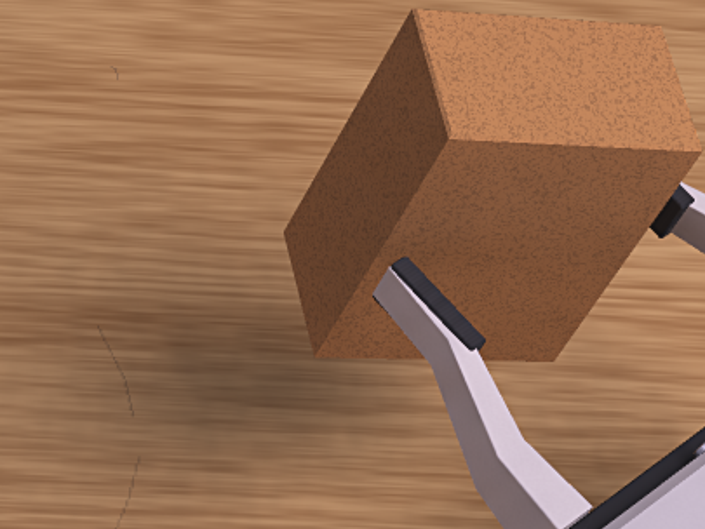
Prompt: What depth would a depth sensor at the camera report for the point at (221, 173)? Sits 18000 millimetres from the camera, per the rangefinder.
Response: About 1006 millimetres, going by the photo. Is 18000 millimetres a typo?

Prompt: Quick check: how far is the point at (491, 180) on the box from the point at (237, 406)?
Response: They're about 162 millimetres apart.

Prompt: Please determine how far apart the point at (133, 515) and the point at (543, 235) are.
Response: Approximately 158 millimetres.

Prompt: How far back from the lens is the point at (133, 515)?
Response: Roughly 941 millimetres from the viewpoint.

